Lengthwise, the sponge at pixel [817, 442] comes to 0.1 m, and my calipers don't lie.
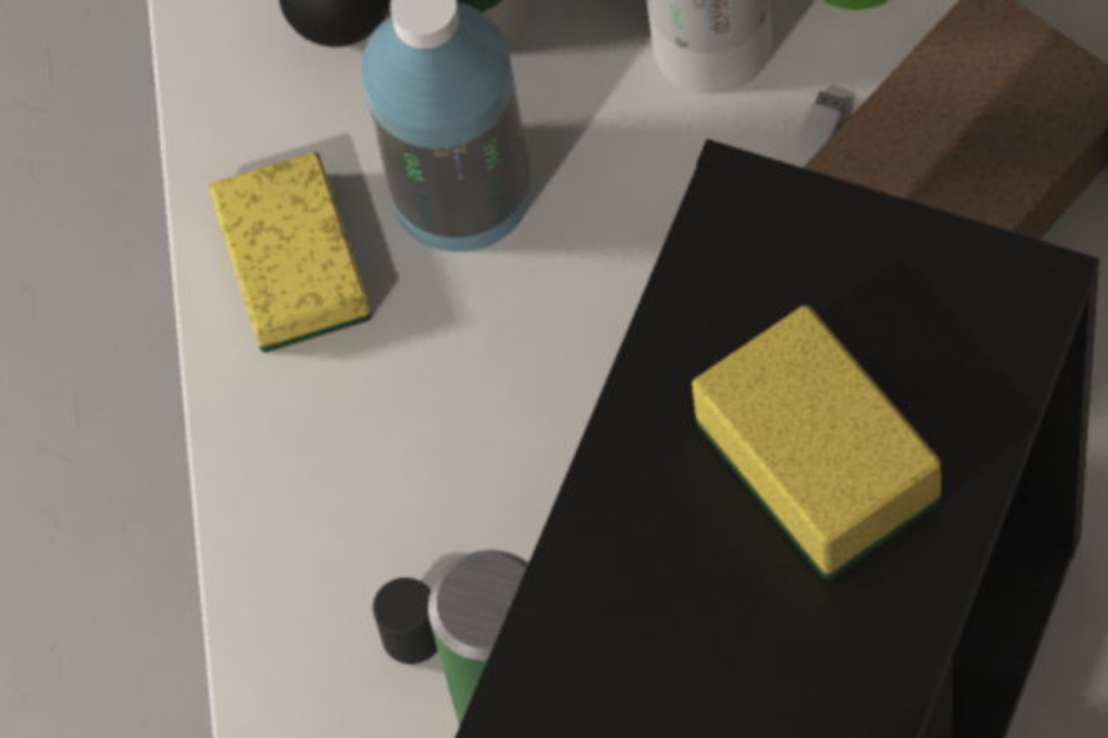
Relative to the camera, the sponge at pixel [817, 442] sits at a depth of 1.81 m.
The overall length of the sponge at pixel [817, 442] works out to 0.1 m.
